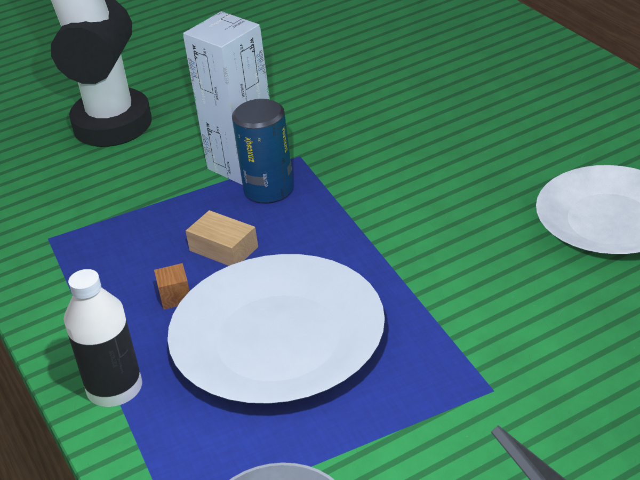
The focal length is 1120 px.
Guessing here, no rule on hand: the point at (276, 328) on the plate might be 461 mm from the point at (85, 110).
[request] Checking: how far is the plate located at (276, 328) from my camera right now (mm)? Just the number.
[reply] 1253
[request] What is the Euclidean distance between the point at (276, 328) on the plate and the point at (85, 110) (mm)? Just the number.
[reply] 534
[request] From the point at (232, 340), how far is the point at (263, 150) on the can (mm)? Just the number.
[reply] 268
